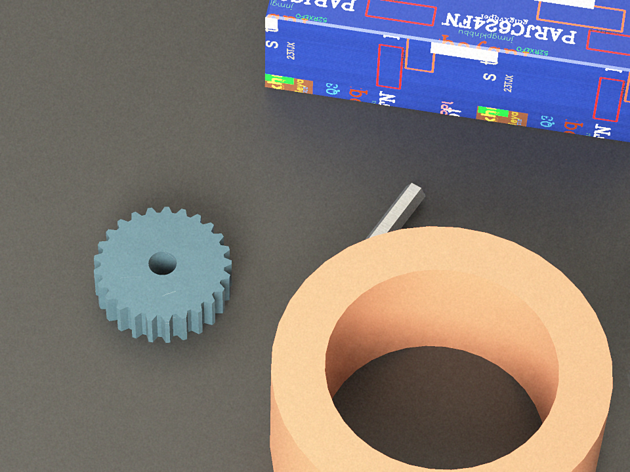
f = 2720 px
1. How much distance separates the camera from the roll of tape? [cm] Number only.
92.2
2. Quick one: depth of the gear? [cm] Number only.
93.6
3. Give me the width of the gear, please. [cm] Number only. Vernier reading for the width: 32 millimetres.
3.2
